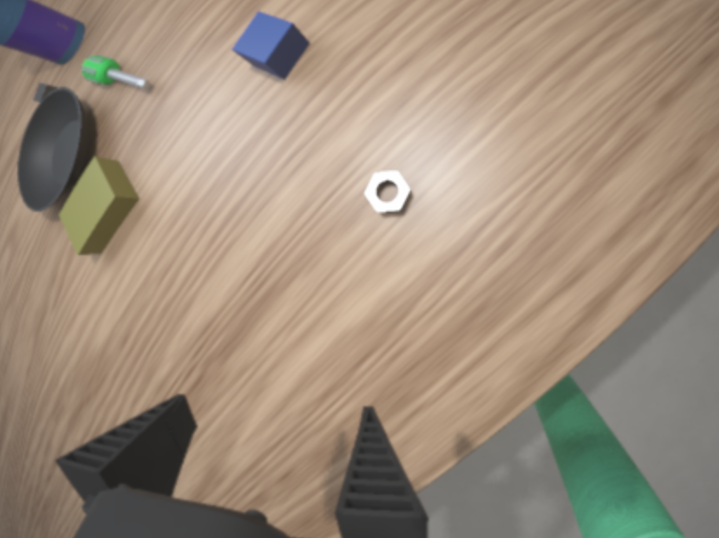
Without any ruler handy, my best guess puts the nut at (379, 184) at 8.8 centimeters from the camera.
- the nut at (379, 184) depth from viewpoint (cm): 28.1
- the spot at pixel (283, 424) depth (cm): 31.8
